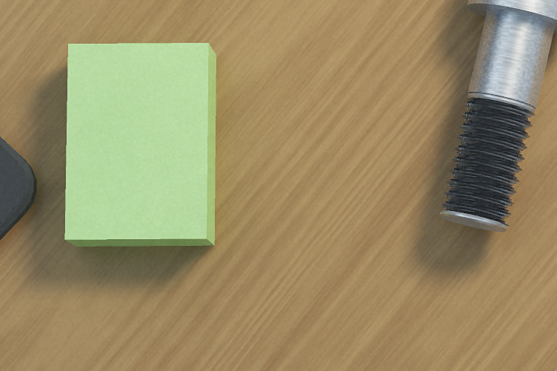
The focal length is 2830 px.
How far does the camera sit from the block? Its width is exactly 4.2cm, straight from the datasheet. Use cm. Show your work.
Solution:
Actual size = 4.2 cm (your figure)
Edge pixels: (66, 144), (214, 145)
Apparent size = √((214 - 66)² + (145 - 144)²) = 148 px
Depth = focal length · actual size / apparent size = 2830 · 4.2 / 148 = 80.3 cm
